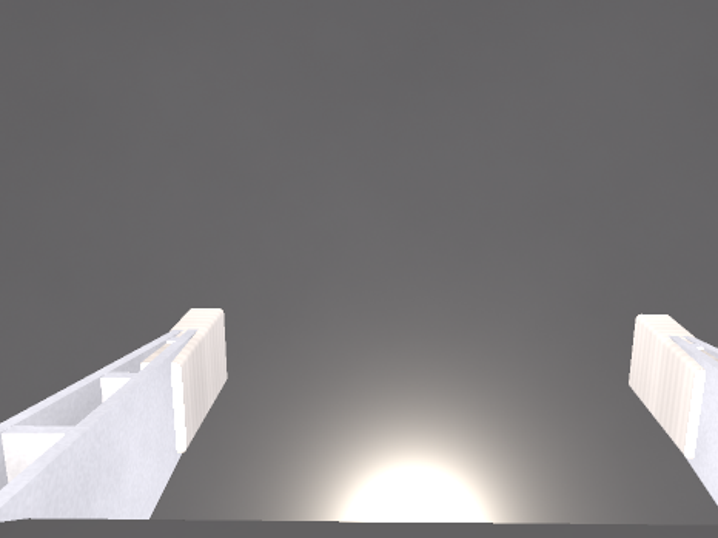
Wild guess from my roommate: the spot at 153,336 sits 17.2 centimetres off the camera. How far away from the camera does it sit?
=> 20.5 centimetres
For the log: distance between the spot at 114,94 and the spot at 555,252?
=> 15.4 centimetres
